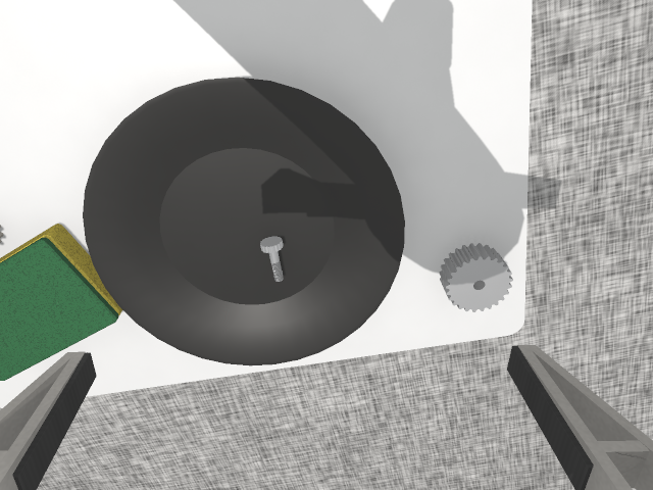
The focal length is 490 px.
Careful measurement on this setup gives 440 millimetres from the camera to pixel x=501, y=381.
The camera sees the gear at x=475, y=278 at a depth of 363 millimetres.
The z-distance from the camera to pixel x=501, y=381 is 440 millimetres.
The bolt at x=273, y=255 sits 353 millimetres from the camera.
